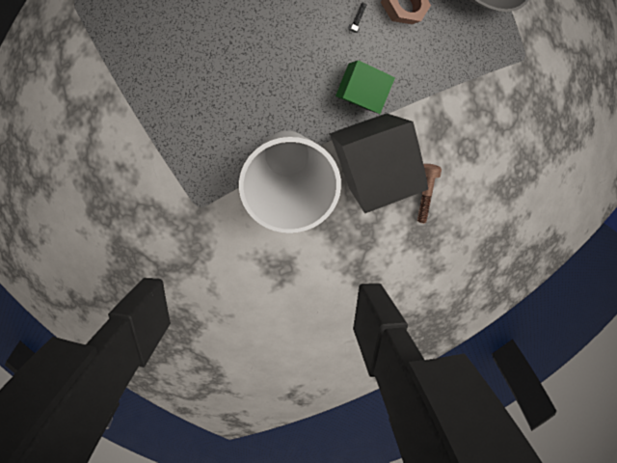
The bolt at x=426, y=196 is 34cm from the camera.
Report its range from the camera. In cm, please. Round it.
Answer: 34
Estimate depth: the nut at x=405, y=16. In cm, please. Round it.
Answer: 23
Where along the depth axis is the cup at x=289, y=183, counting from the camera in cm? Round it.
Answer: 31
